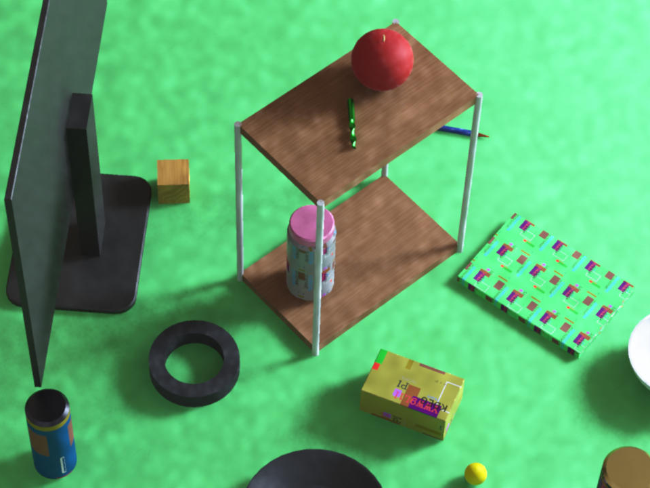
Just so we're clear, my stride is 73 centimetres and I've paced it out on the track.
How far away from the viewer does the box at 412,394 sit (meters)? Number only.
2.7

